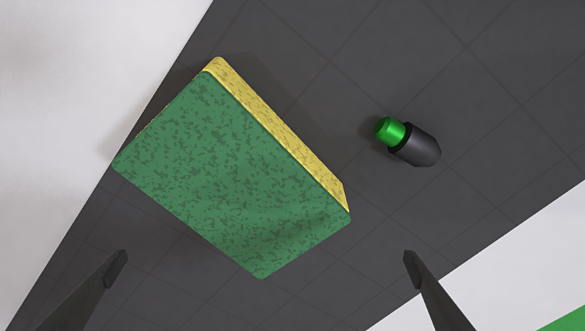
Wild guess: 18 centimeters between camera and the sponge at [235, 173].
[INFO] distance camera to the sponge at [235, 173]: 16.3 centimeters
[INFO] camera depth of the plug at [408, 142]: 17.5 centimeters
